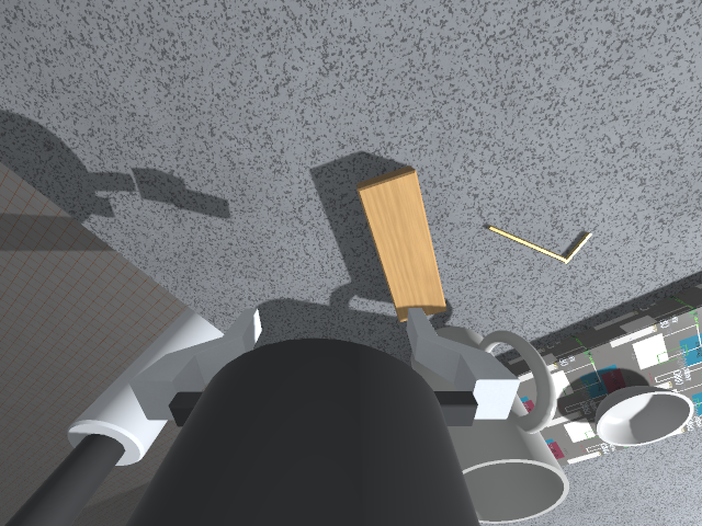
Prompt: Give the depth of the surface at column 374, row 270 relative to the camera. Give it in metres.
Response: Approx. 0.23 metres.

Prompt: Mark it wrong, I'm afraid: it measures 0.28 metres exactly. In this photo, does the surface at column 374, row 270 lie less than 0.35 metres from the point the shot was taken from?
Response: Yes.

